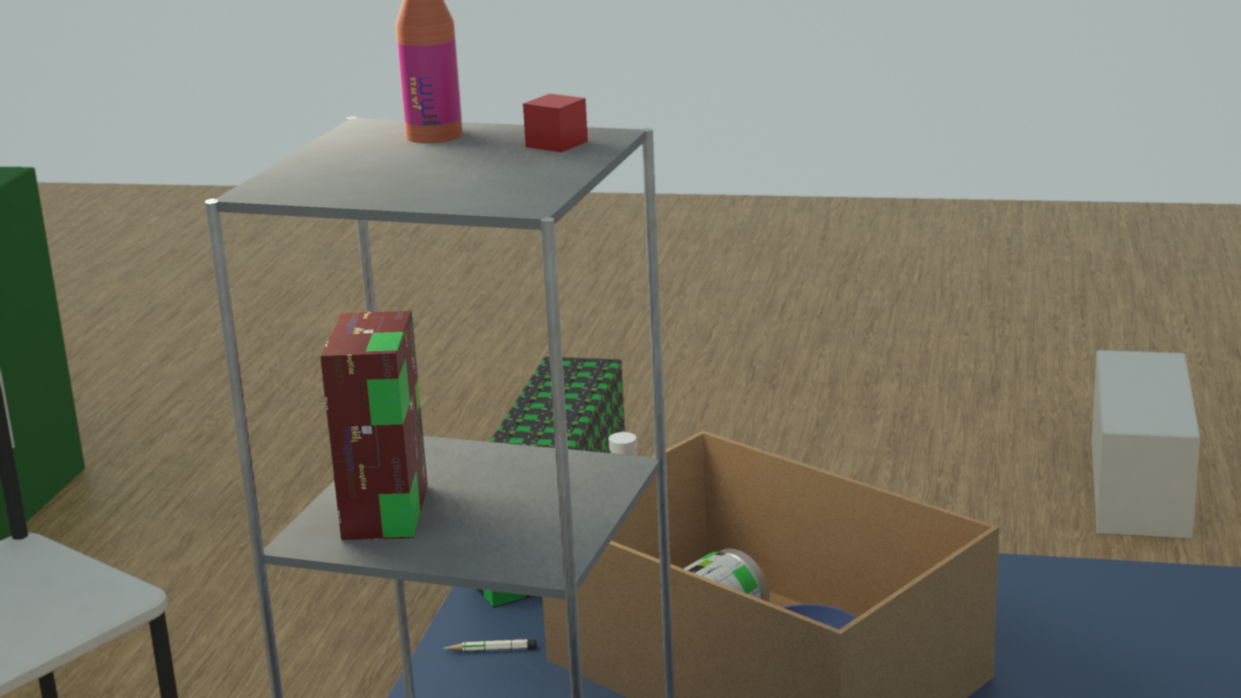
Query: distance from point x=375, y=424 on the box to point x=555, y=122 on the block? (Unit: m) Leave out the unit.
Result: 0.28
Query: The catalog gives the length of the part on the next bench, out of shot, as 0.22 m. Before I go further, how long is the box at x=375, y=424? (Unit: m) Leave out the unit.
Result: 0.19
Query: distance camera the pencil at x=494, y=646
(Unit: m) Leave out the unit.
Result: 1.97
